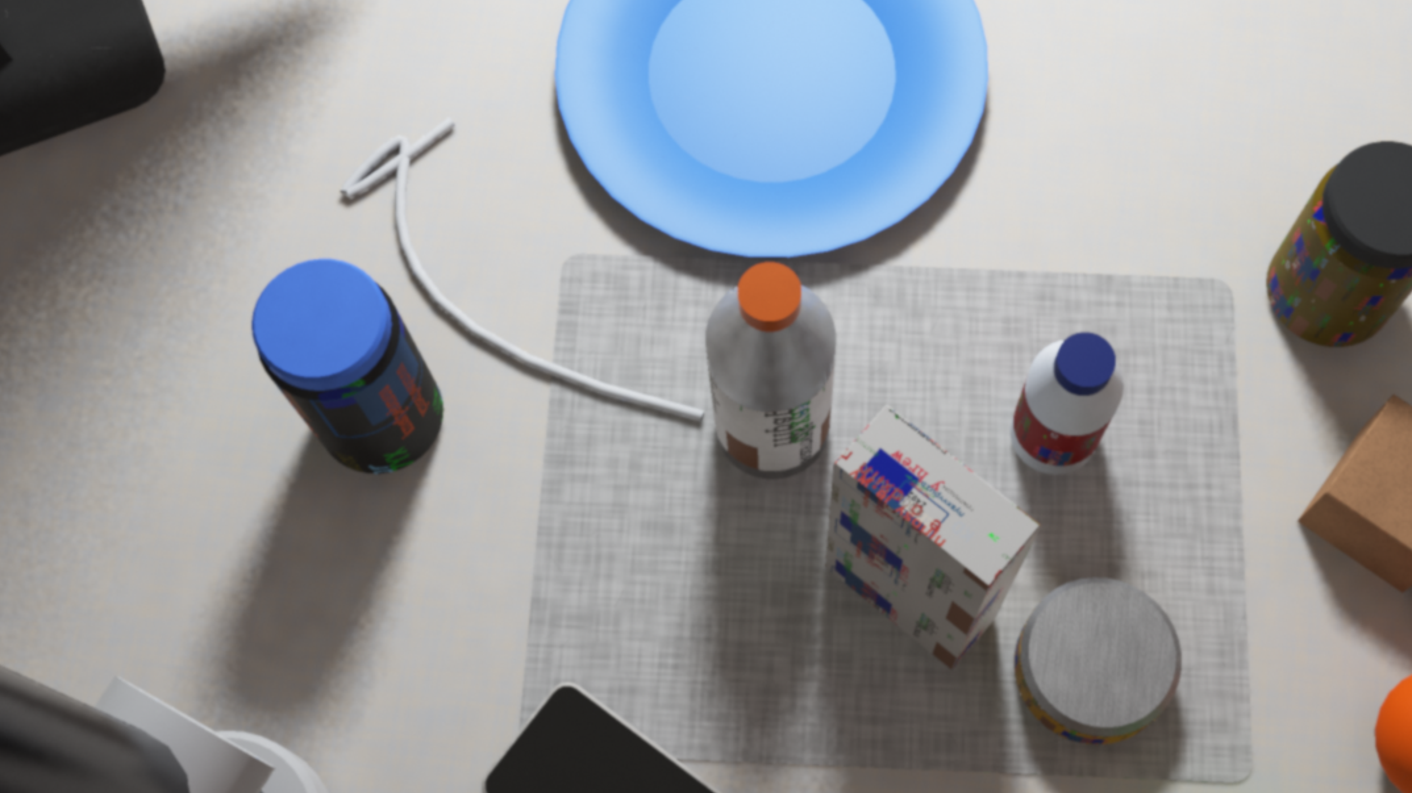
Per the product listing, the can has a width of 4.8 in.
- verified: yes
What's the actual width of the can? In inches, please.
4.8 in
